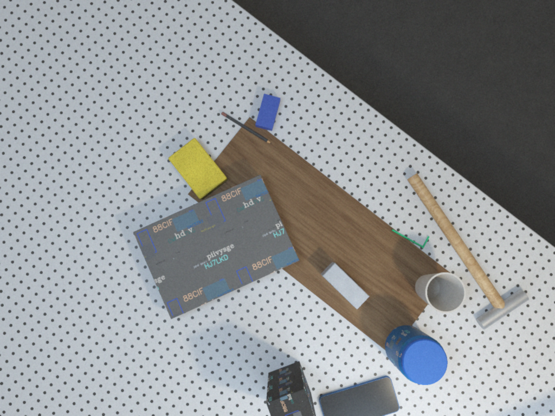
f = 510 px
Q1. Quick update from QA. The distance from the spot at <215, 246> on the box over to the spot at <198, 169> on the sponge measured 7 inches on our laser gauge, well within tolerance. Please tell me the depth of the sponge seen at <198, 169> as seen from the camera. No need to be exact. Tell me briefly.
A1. The depth is 45 inches.

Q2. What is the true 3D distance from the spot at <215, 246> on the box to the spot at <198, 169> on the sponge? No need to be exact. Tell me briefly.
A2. 7 inches

